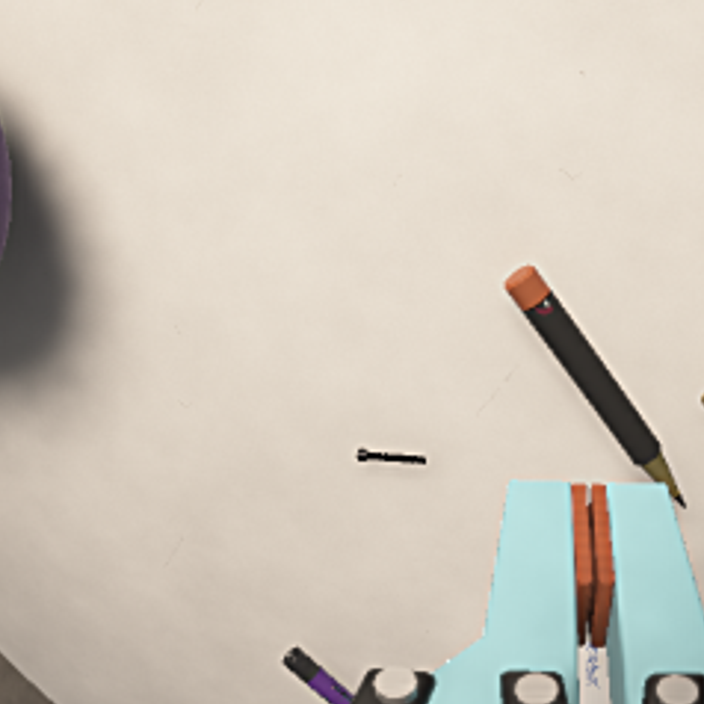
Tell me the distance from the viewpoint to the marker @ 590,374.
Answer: 0.242 m
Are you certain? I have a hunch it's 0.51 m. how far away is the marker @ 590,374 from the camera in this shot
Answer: 0.242 m
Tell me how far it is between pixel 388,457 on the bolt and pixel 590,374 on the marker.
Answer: 0.078 m
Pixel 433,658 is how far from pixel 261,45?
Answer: 0.249 m
